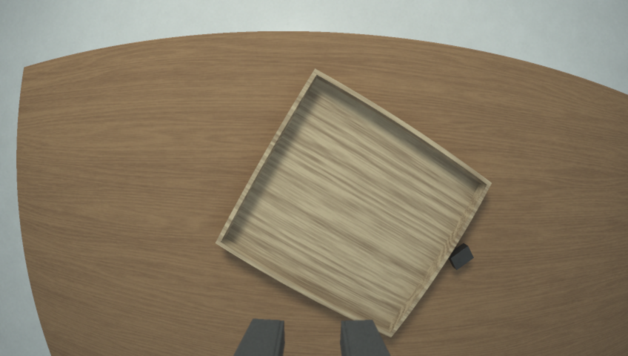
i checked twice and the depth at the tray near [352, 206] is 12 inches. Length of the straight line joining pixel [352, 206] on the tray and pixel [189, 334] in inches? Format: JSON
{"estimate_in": 10}
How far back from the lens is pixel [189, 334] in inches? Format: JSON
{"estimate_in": 12.8}
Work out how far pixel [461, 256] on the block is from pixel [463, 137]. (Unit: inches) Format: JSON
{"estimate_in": 5}
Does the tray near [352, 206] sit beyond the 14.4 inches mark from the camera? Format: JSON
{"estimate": false}
